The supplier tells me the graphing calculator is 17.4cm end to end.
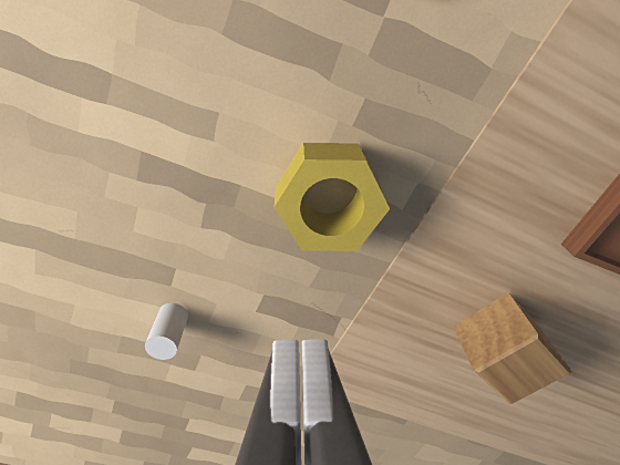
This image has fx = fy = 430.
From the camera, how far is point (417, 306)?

The depth is 21.3cm.

